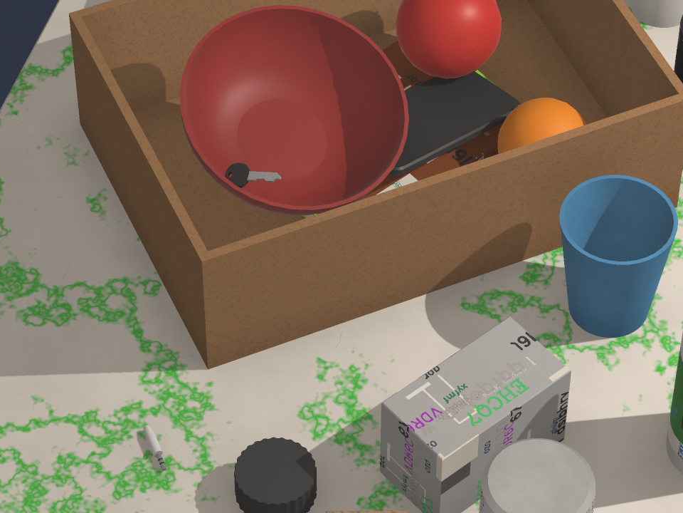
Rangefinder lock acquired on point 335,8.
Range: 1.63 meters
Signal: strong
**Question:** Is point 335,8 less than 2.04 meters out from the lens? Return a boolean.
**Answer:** True

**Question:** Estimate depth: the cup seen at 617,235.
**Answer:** Around 1.52 meters.

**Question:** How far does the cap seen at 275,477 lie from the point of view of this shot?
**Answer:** Around 1.44 meters.

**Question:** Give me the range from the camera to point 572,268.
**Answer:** Around 1.49 meters.

